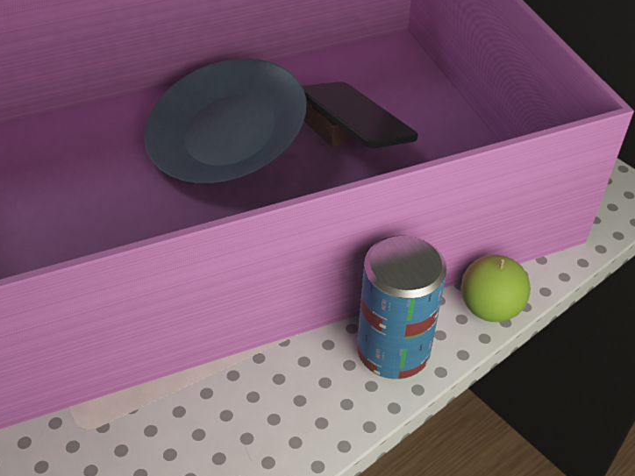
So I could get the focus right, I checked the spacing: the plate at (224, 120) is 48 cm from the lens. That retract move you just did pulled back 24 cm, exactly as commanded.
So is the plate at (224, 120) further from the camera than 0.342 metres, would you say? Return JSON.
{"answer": true}
